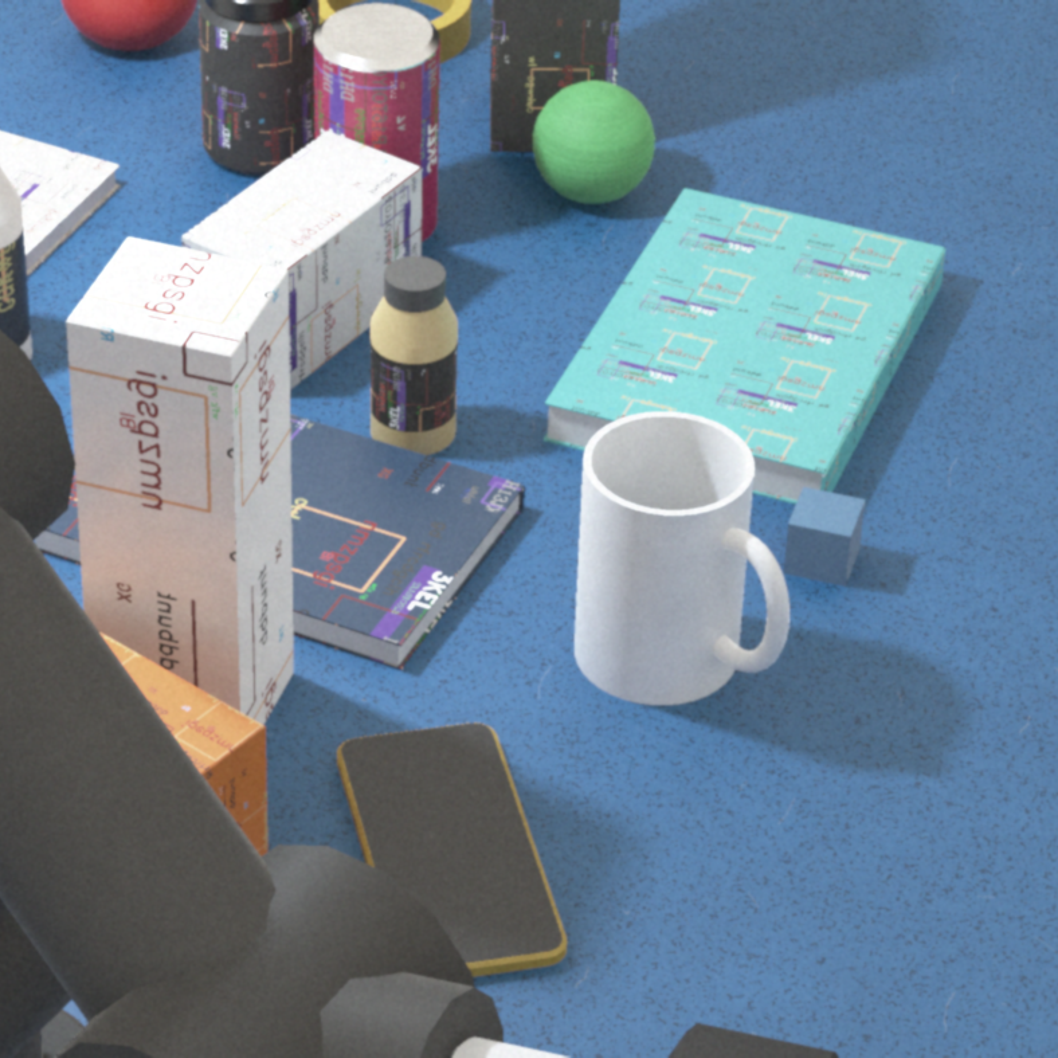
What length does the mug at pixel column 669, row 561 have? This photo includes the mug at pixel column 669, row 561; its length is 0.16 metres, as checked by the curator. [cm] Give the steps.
True size ≈ 16.0 cm (as stated)
Answer: 16.0 cm
